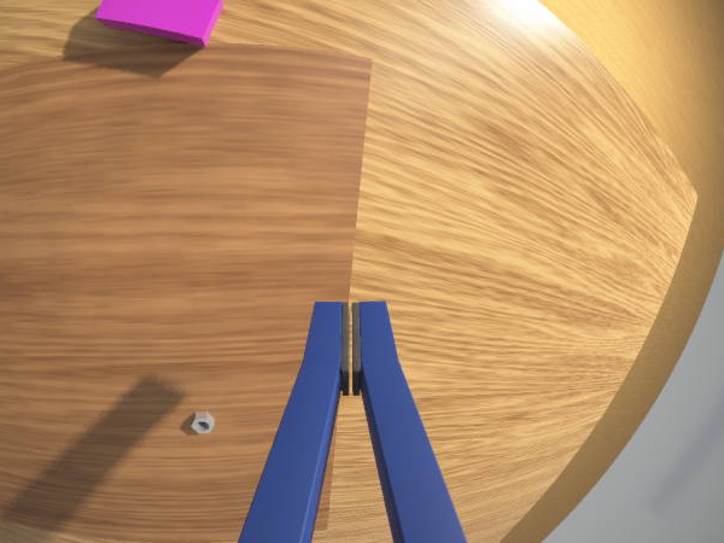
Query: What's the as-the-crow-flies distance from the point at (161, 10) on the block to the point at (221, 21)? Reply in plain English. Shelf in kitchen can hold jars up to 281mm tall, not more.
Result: A string stretched from the point at (161, 10) on the block to the point at (221, 21) would measure 31mm.
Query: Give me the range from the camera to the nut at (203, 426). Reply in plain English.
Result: Seen from the camera, the nut at (203, 426) lies at a depth of 190mm.
